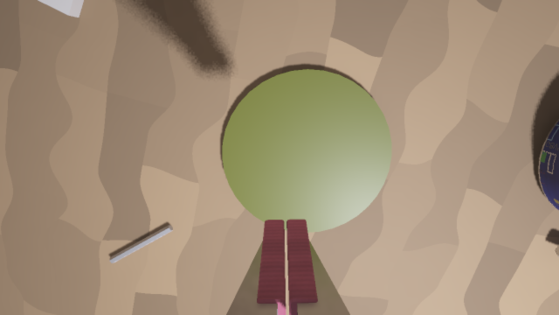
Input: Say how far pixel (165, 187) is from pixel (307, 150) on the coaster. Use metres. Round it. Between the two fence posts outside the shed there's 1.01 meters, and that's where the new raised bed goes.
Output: 0.09 meters
